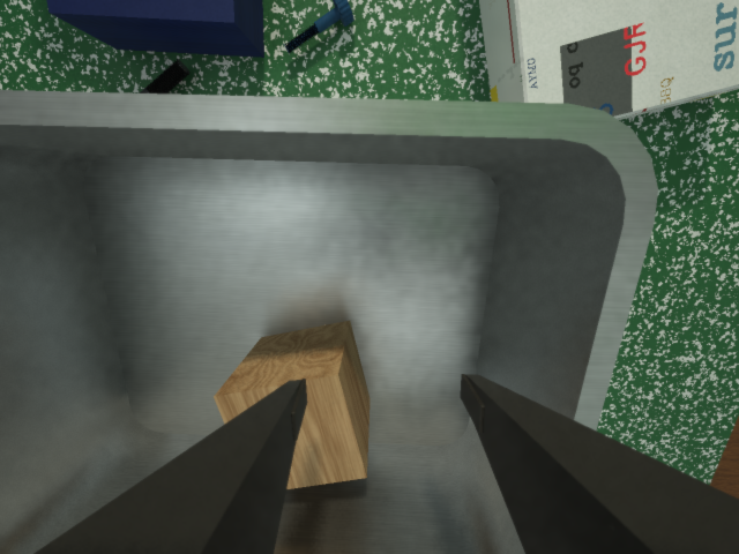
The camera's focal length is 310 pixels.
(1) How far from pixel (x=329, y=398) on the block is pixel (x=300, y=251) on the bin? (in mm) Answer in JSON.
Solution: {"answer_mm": 68}
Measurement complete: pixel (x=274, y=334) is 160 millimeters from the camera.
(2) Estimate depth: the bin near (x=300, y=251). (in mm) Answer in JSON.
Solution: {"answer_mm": 147}
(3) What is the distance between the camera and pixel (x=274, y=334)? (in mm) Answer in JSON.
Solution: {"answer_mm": 160}
